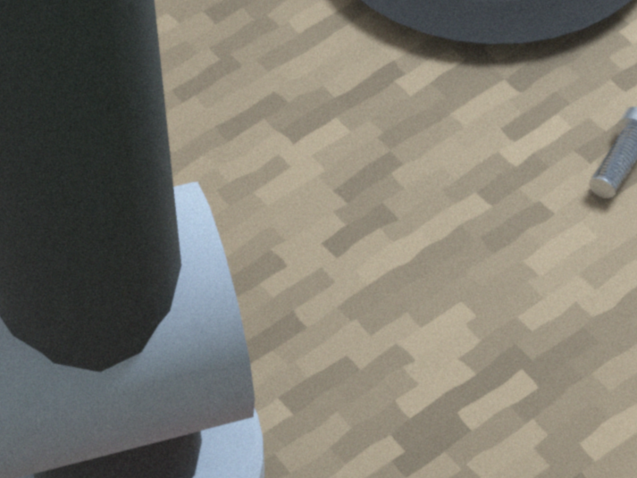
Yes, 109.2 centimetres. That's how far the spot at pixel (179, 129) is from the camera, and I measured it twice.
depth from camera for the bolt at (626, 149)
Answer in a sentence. The bolt at (626, 149) is at a depth of 105.5 centimetres.
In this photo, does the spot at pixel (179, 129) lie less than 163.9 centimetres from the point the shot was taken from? yes
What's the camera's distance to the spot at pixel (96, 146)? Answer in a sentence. Seen from the camera, the spot at pixel (96, 146) lies at a depth of 68.2 centimetres.
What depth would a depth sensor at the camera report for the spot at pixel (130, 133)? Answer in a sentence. Relative to the camera, the spot at pixel (130, 133) sits at a depth of 69.1 centimetres.
